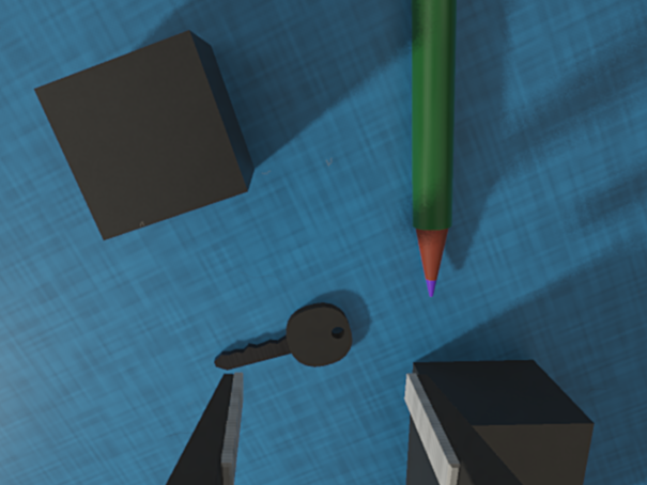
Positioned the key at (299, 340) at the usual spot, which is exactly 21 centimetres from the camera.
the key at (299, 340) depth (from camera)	21 centimetres
